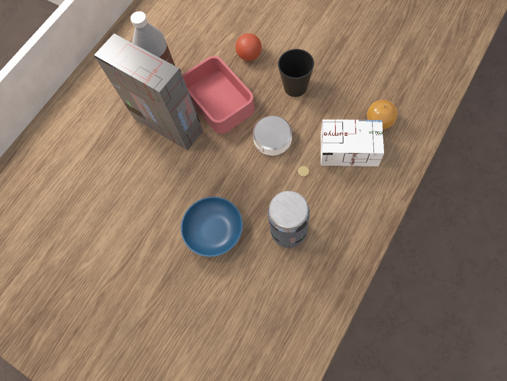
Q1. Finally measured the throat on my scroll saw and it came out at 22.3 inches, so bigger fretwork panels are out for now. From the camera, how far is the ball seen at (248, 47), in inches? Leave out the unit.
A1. 39.8

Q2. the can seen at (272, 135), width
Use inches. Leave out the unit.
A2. 3.3

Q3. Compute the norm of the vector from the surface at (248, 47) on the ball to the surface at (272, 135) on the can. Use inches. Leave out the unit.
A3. 9

